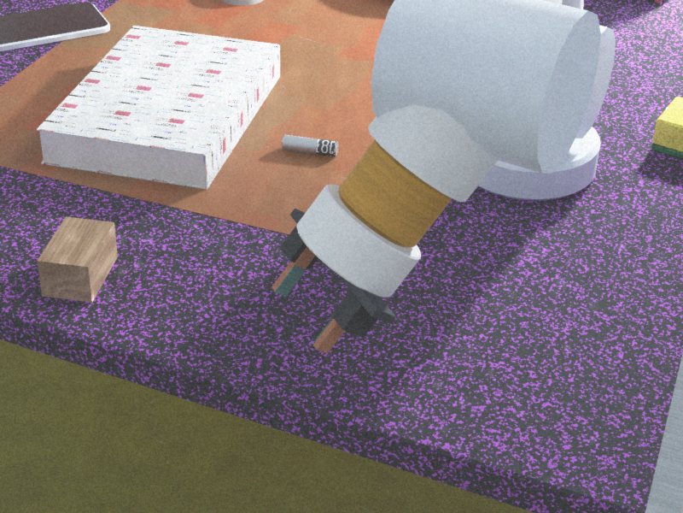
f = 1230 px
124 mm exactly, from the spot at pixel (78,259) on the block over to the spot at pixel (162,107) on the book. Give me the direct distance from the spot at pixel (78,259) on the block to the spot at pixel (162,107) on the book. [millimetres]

124 mm

